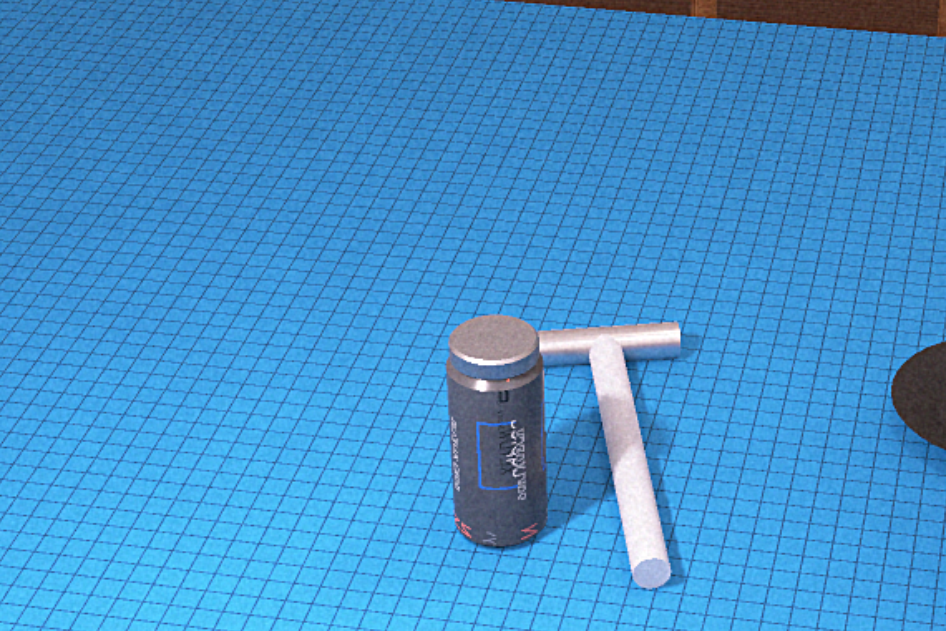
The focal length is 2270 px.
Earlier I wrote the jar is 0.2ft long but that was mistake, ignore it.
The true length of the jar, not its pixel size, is 0.5ft.
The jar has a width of 0.2ft.
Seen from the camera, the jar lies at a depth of 4.7ft.
